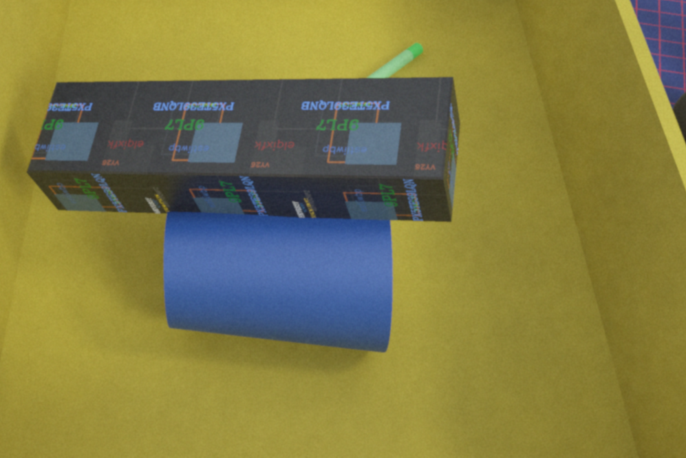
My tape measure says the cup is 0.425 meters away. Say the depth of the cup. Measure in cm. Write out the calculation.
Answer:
Depth = 42.5 cm, as given
No estimate is needed, so the answer is 42.5 cm.
